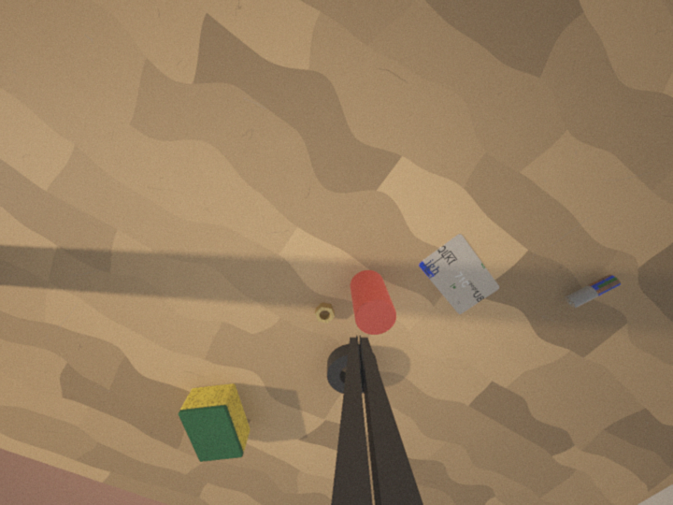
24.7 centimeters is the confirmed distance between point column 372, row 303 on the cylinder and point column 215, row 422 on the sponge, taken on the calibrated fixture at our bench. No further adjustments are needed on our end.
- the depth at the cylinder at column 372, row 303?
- about 24.4 centimeters
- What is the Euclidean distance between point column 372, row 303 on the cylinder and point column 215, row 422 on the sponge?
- 24.7 centimeters
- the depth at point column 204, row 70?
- about 23.2 centimeters
